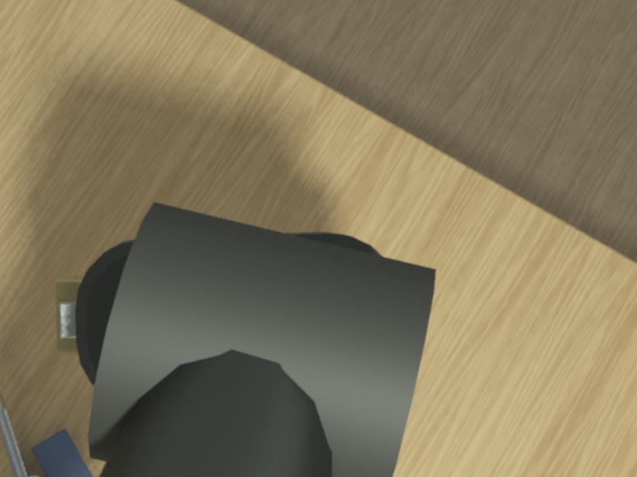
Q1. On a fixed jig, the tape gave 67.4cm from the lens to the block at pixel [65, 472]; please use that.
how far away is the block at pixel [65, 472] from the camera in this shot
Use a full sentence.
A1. Along the camera's viewing axis, the block at pixel [65, 472] is 67.4cm out.

